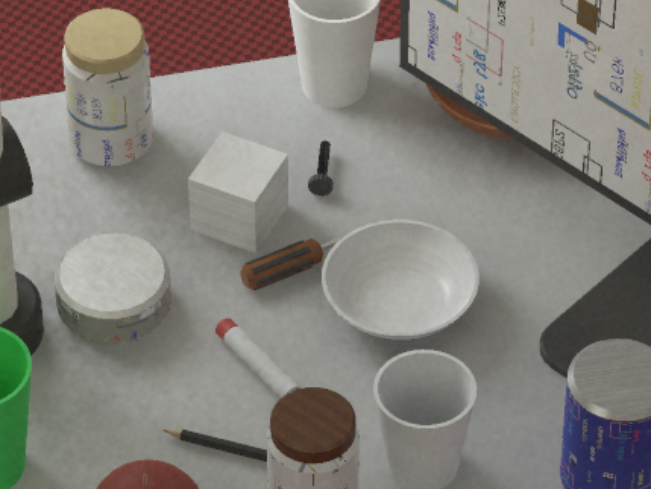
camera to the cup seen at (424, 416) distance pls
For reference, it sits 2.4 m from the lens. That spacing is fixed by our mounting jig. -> 2.4 m.
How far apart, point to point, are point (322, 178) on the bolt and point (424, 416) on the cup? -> Approx. 0.25 m.
